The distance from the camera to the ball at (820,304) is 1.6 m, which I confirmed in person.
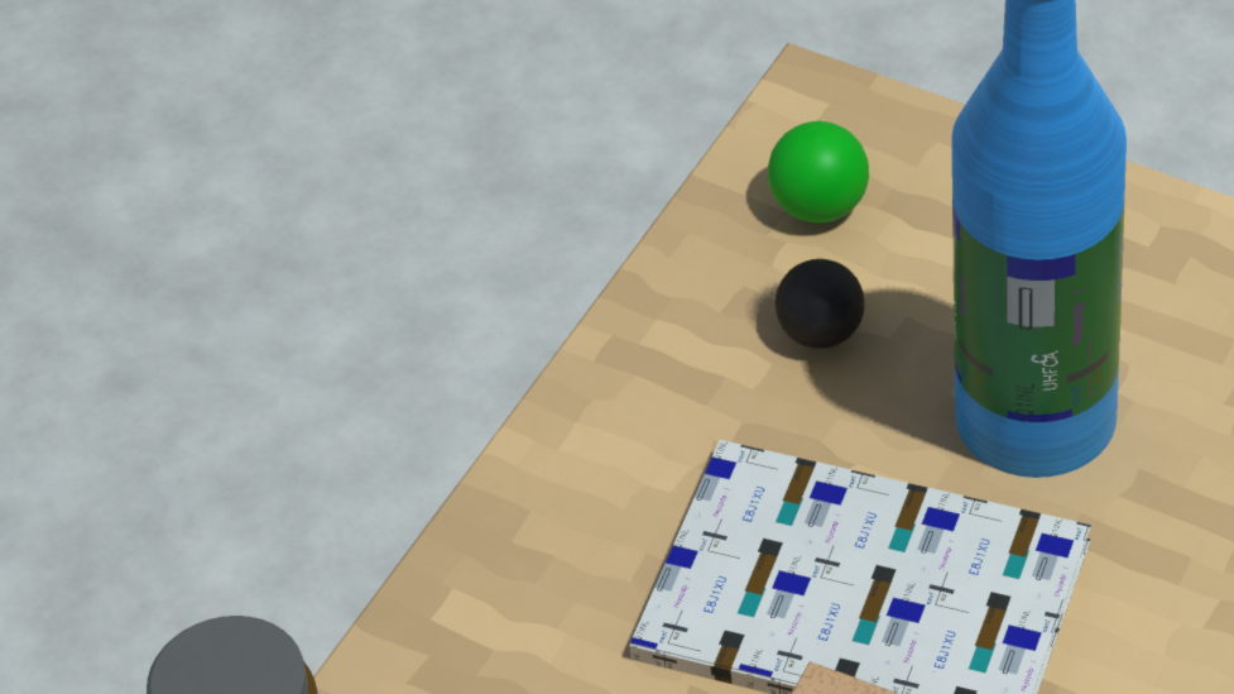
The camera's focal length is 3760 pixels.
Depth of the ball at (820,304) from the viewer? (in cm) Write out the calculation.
Distance = 160.0 cm (given)
There's nothing to calculate: the depth is 160.0 cm.
